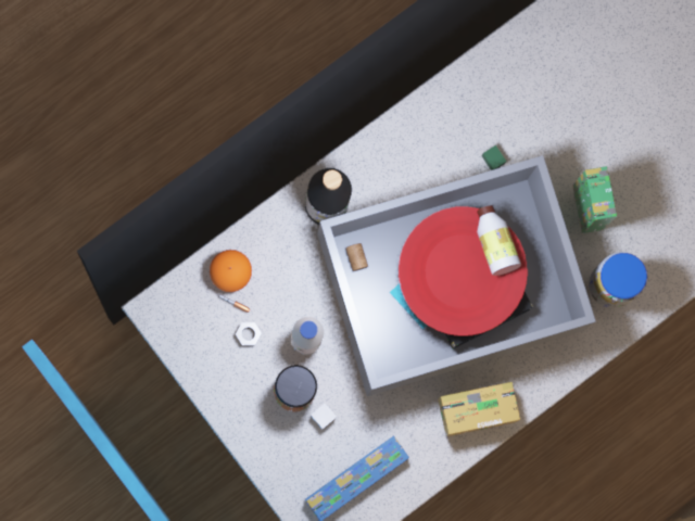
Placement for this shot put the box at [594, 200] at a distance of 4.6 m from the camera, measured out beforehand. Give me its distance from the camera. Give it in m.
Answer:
I'll go with the given 4.6 m.
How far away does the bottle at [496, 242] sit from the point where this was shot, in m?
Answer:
The camera is 4.6 m from the bottle at [496, 242].
